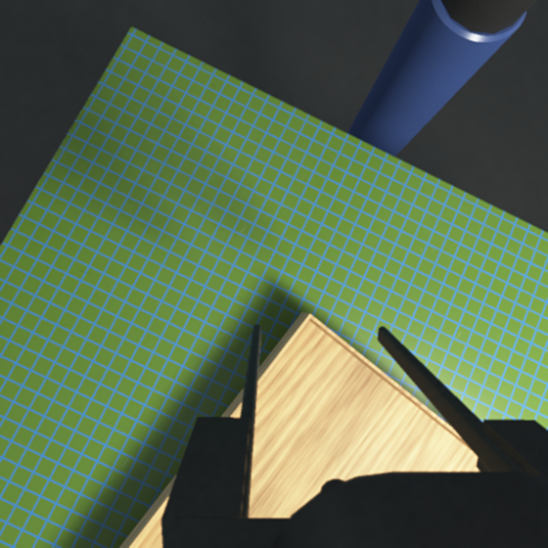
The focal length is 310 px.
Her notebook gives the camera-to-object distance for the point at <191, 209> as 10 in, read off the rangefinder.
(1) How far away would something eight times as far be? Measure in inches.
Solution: That comes to 80 in.
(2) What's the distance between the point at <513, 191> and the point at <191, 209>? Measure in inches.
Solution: It comes to 55 in.
